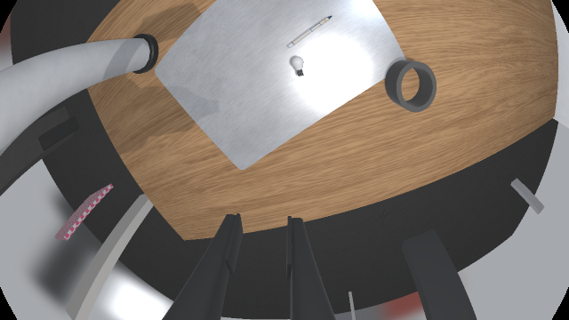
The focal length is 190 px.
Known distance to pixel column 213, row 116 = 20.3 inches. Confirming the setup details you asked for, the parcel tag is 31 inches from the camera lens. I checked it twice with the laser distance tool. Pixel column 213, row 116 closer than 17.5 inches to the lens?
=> No.
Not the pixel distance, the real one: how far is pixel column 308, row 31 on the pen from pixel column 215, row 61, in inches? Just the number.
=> 9.7
